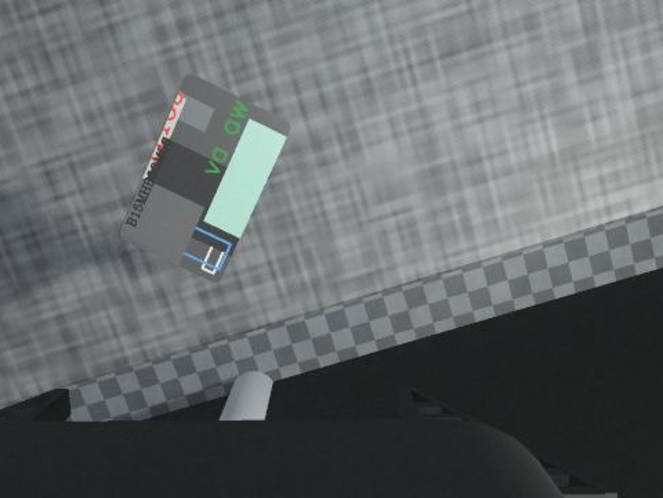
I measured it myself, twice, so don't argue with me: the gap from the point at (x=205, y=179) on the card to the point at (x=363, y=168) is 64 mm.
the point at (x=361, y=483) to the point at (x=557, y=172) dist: 187 mm.
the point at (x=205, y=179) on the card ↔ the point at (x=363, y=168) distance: 64 mm.
